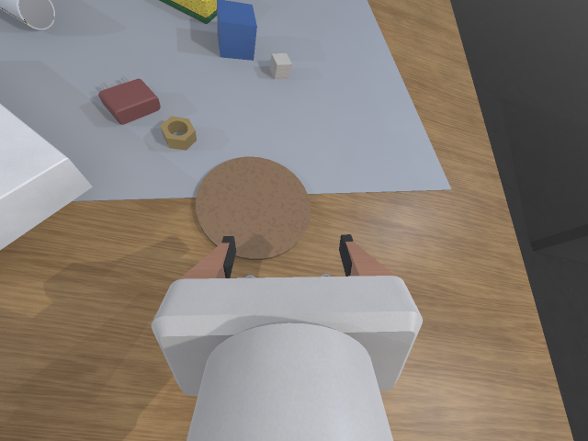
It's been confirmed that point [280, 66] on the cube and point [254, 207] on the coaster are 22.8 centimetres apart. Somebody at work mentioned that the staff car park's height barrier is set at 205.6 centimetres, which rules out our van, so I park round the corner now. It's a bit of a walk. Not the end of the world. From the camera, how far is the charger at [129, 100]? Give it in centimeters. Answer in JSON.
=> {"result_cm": 29.9}
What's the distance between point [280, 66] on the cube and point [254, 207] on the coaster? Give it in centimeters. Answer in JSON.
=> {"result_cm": 22.8}
